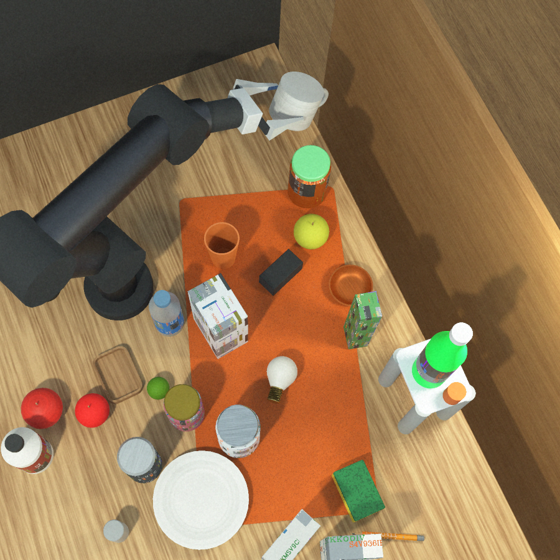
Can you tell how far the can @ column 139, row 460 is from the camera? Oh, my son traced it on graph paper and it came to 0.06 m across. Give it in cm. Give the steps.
Real size: about 6.0 cm (as stated)
Endpoints: (126, 473), (153, 446)
Size in pixels = sqrt((153 - 126)^2 + (473 - 446)^2) = 38 px
Focal length: about 820 px
Depth = focal length * real size / size in pixels = 820 * 6.0 / 38 = 129.5 cm
